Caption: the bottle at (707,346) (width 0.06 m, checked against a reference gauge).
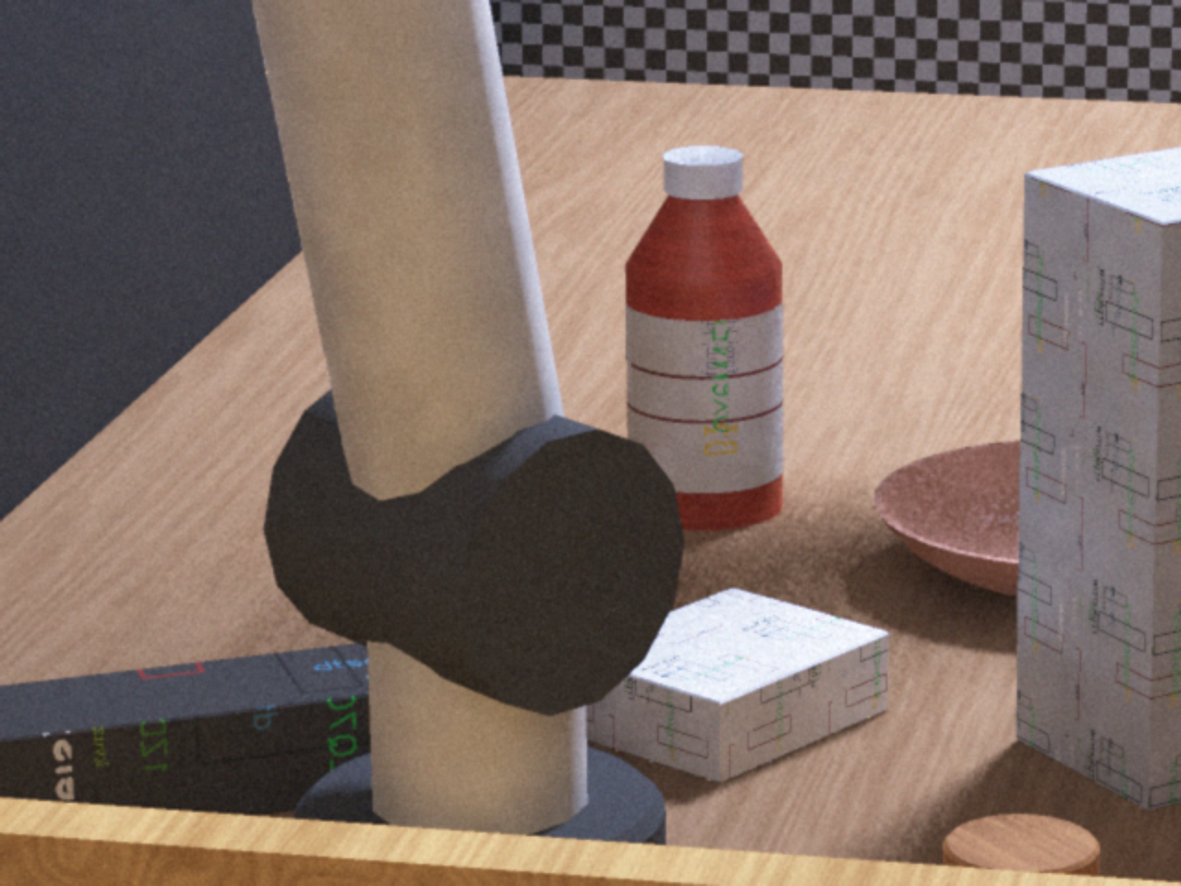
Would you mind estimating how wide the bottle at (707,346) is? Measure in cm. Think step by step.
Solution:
True span ≈ 6.0 cm (your figure)
Answer: 6.0 cm
